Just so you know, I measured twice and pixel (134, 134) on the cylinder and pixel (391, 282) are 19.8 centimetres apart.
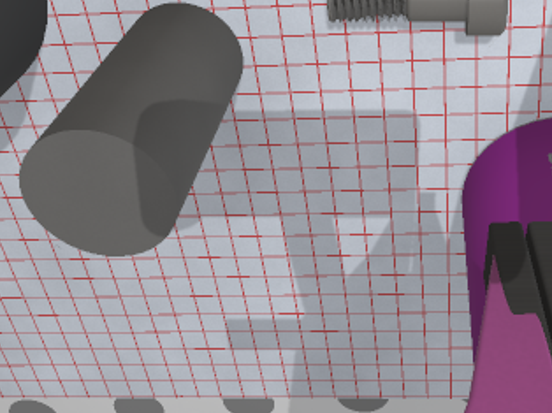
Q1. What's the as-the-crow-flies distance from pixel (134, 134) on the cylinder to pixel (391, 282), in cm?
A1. 19.8

